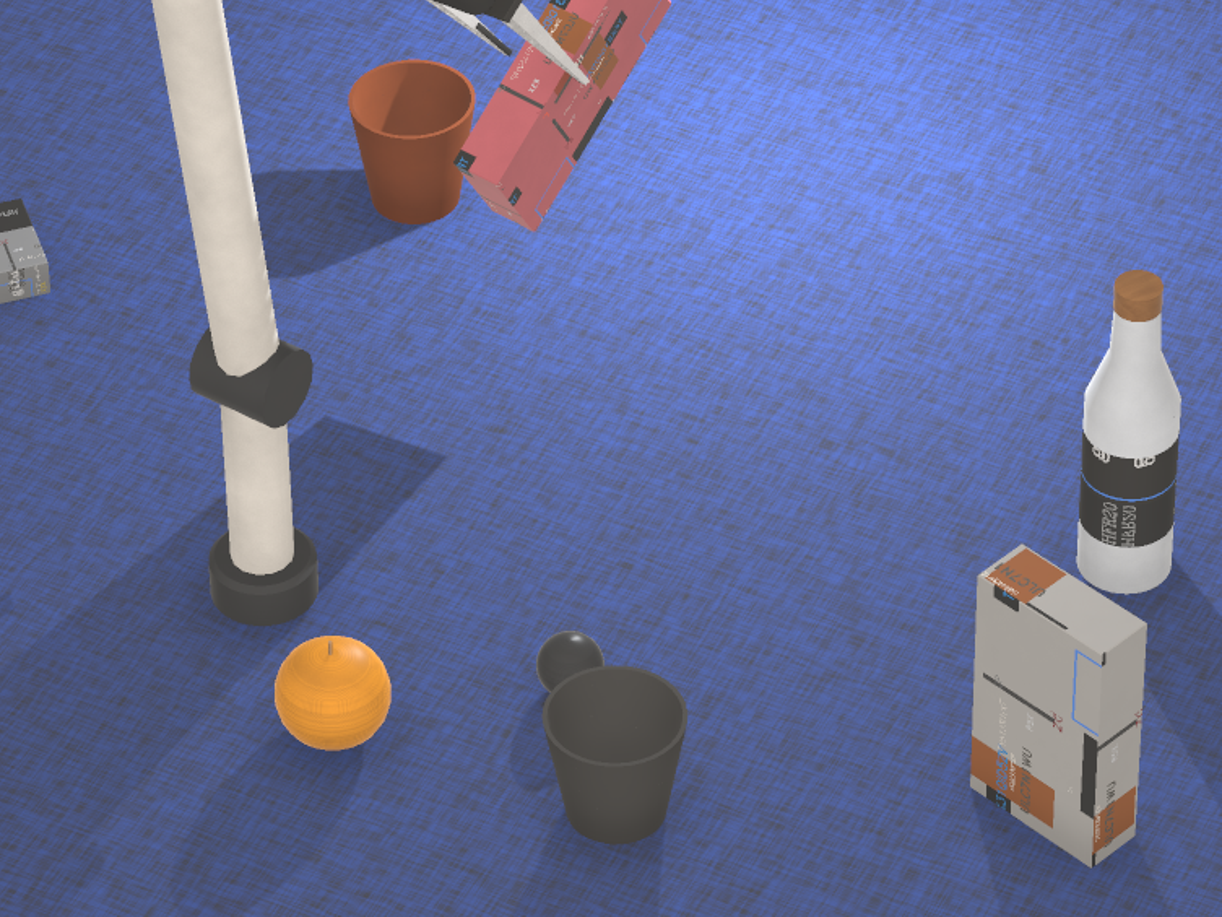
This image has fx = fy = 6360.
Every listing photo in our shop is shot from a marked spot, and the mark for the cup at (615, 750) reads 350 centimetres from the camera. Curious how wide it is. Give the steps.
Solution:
Distance ≈ 350.0 cm, as given
Edge pixels: (551, 754), (678, 754)
Size in the image = 678 − 551 = 127 px
Physical size = distance × size in the image / focal length = 350.0 × 127 / 6360 = 7.0 cm
